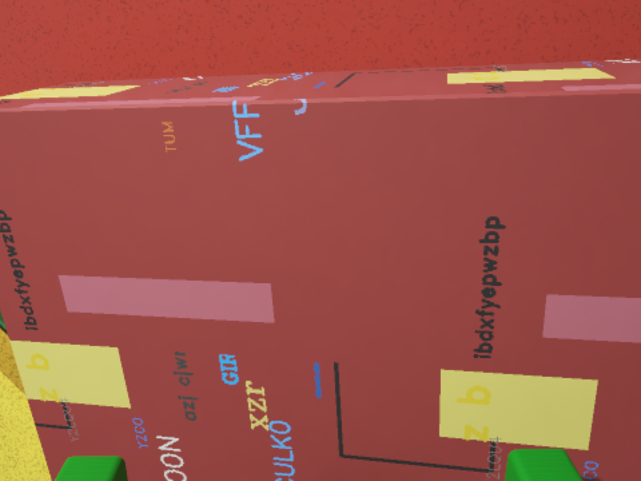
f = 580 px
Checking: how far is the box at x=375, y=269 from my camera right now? I'd estimate 14.3 cm.
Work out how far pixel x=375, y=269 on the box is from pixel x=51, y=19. Somewhere around 14.5 cm.
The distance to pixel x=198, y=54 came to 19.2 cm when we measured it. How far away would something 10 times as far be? That would be 192 cm.
